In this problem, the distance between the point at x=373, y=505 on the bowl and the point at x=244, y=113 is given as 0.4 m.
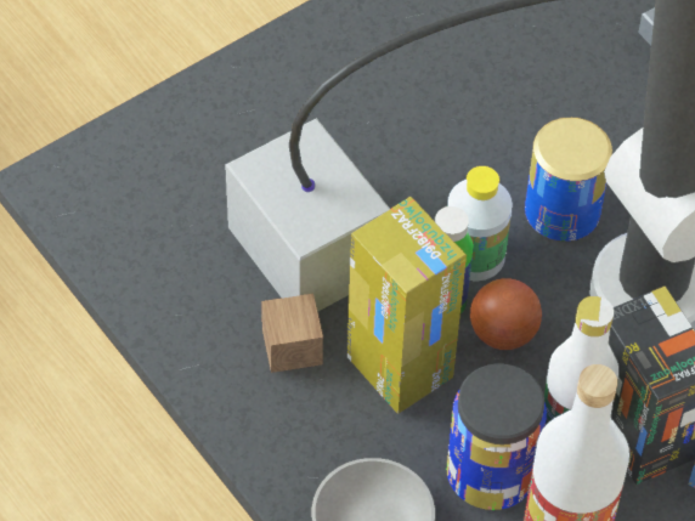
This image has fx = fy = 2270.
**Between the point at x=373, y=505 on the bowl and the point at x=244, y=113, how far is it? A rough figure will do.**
0.4 m

